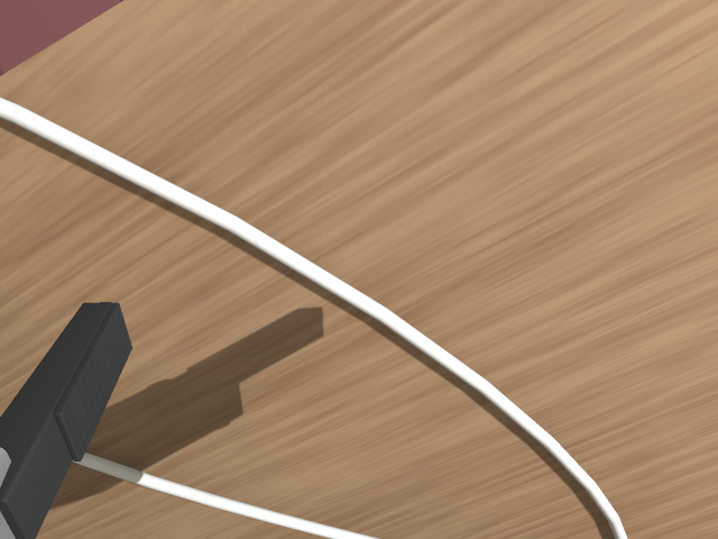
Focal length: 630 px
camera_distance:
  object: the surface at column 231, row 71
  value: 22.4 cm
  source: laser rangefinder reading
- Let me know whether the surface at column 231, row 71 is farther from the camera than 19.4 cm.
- Yes
